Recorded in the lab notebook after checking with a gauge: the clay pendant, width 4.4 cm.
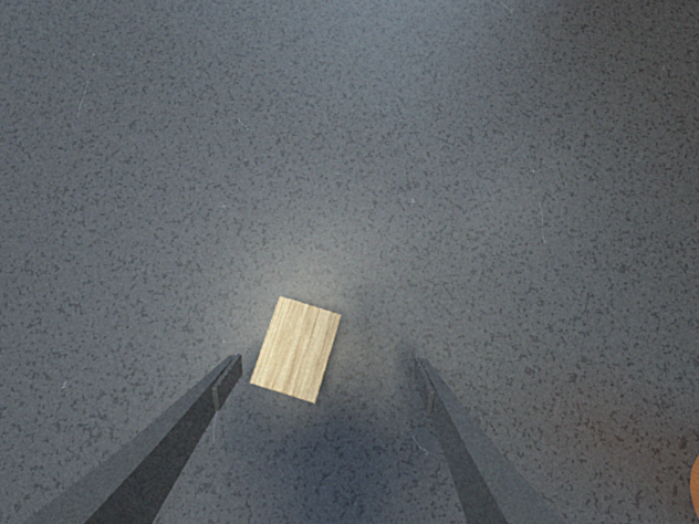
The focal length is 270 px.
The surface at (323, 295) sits 18.2 cm from the camera.
